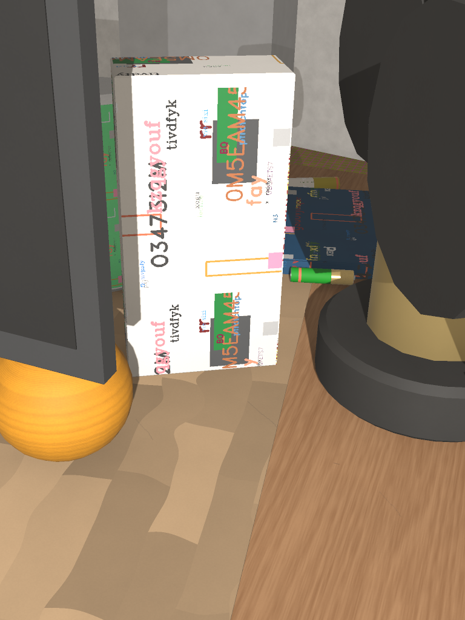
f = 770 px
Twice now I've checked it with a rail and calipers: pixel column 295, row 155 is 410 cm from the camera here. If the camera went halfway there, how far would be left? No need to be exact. Going by the figure you gave, it's 205 cm.
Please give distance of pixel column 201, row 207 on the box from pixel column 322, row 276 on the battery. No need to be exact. I get 19 cm.
